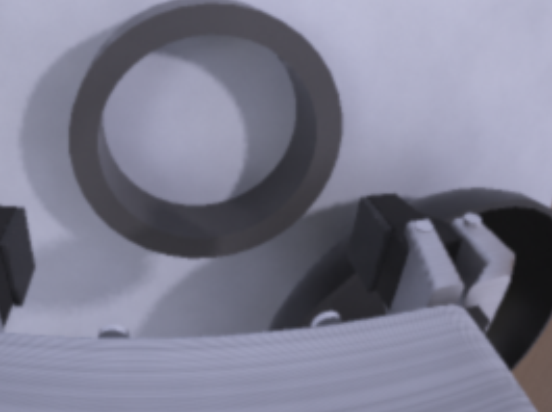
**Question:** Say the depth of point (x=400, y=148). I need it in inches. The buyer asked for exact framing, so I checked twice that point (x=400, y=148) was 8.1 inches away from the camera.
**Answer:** 8.1 inches

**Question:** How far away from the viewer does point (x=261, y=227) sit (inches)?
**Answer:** 6.9 inches

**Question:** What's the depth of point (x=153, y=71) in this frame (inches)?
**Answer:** 6.2 inches

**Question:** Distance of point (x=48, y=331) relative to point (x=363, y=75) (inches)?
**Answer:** 7.6 inches

